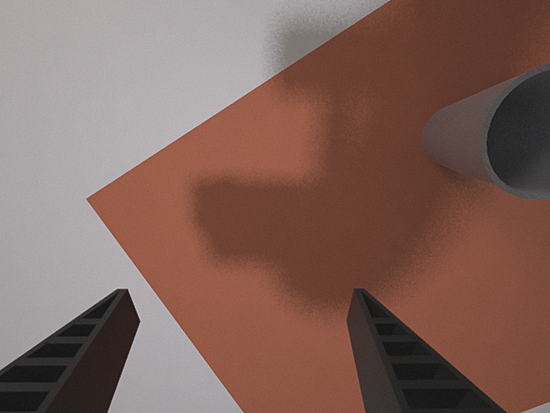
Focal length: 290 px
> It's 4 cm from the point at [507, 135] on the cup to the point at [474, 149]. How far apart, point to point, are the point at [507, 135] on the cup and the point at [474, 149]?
I get 4 cm.
